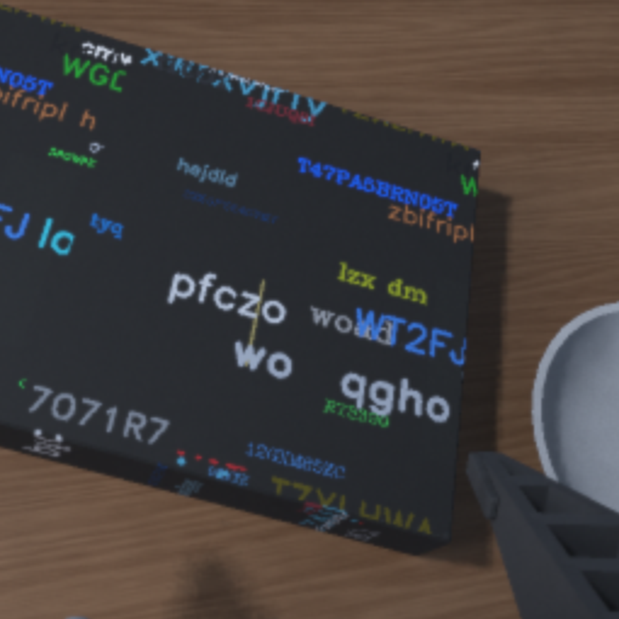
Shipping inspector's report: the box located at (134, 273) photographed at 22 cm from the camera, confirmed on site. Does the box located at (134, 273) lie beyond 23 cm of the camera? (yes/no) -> No
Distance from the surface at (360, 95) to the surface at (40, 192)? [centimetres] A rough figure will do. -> ~12 cm
